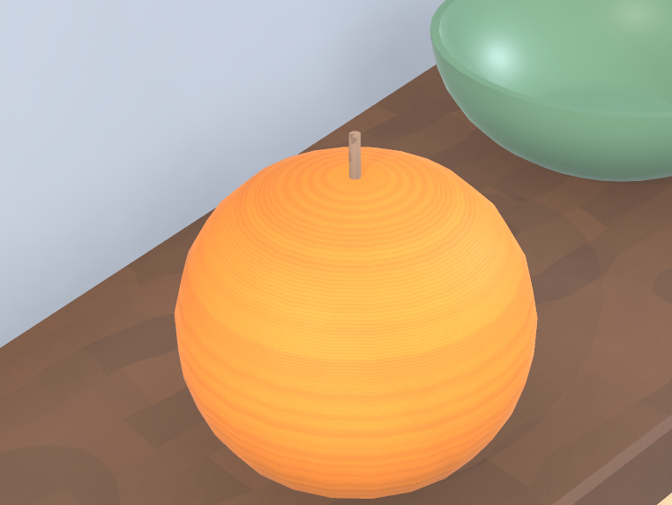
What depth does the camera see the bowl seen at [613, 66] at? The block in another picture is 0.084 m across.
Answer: about 0.457 m
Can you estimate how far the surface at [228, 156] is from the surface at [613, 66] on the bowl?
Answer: about 0.156 m
